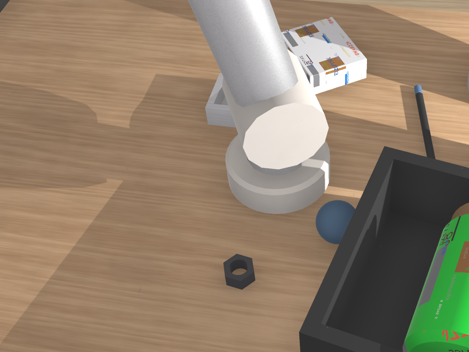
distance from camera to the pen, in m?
0.771 m
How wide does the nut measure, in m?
0.025 m
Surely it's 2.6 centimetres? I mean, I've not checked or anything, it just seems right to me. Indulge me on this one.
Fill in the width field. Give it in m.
0.025 m
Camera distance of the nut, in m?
0.659 m
